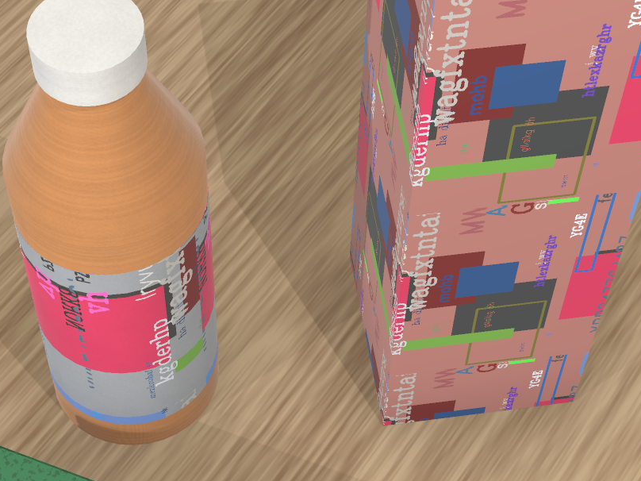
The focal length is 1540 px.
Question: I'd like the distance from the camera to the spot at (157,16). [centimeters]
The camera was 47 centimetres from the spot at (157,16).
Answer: 47 centimetres

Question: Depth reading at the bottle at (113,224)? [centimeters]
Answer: roughly 31 centimetres

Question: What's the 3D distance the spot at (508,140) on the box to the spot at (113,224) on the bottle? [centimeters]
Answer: roughly 8 centimetres

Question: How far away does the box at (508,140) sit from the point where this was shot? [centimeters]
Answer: roughly 30 centimetres

